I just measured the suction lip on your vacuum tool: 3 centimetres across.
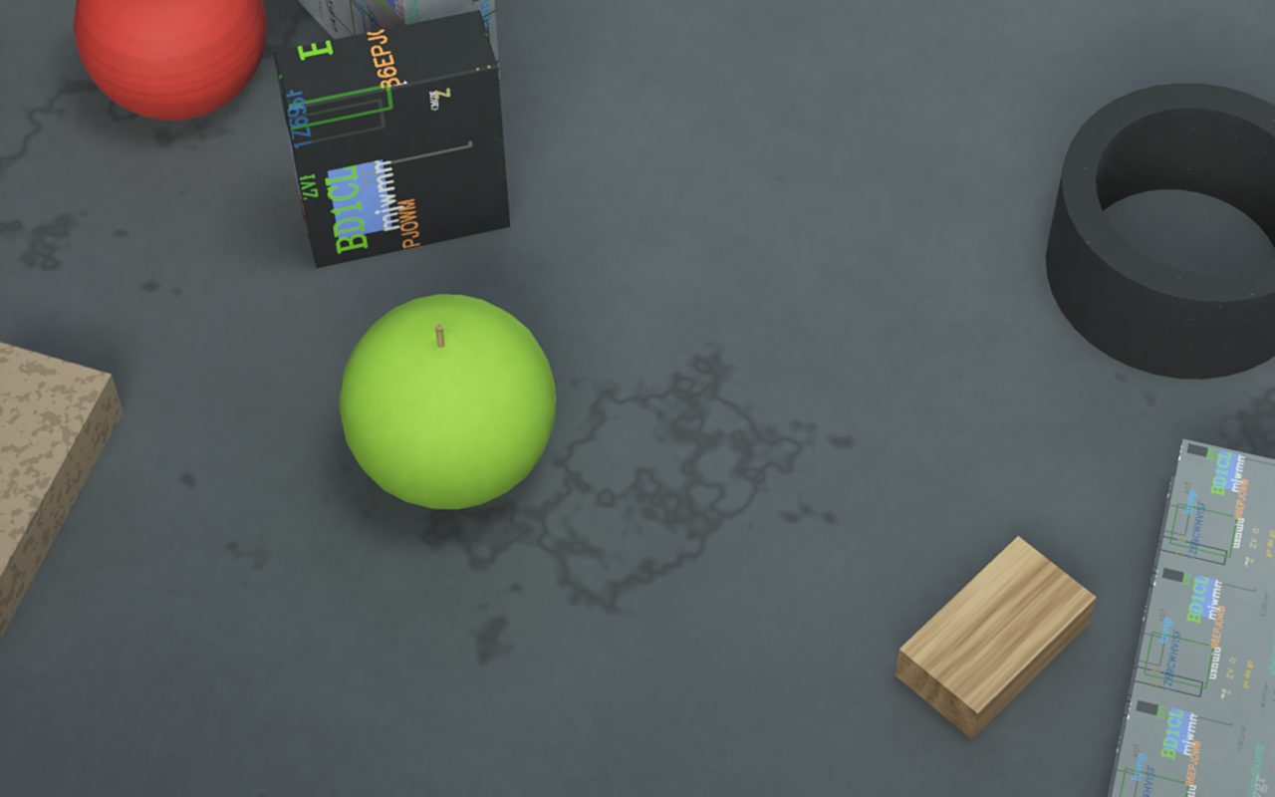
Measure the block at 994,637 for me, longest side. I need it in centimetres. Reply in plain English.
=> The overall length of the block at 994,637 works out to 6 centimetres.
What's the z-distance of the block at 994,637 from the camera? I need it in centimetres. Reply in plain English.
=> The camera is separated from the block at 994,637 by 87 centimetres.
